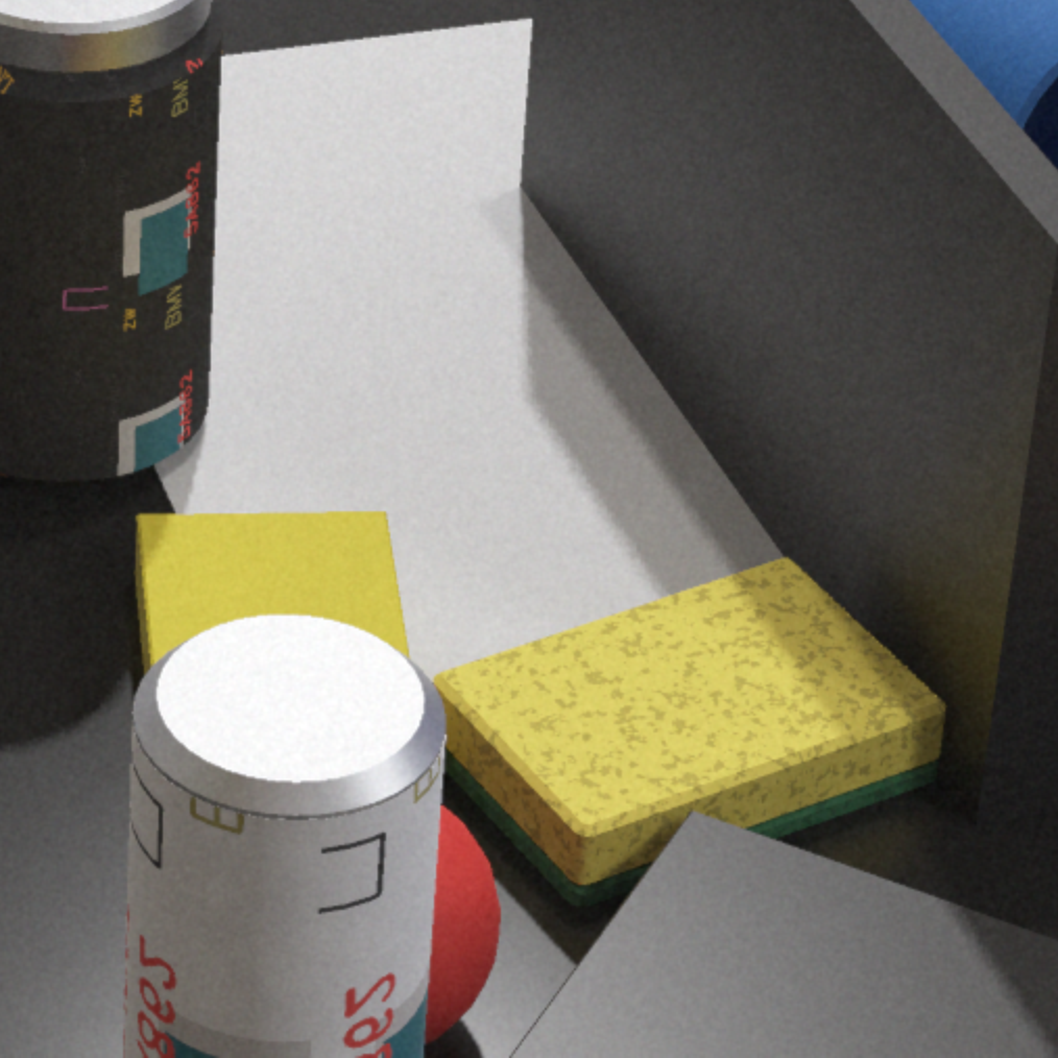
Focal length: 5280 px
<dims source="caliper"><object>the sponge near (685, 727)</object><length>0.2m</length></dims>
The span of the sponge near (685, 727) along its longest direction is 0.2m.
